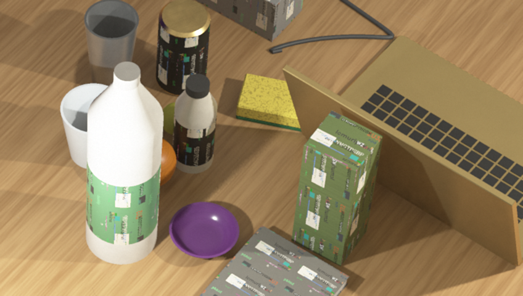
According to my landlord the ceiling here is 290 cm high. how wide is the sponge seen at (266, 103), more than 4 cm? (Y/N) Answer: Y
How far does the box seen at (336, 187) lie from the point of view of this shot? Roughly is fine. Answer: approx. 274 cm
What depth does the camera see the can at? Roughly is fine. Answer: approx. 292 cm
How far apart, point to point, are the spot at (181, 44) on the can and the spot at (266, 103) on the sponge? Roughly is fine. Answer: approx. 14 cm
